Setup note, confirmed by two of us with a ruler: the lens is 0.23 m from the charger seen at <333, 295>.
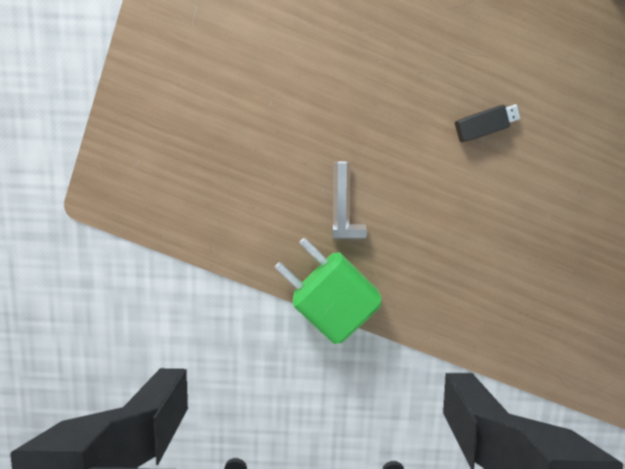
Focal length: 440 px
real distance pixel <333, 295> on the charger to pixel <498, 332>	0.106 m
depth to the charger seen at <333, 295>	0.23 m
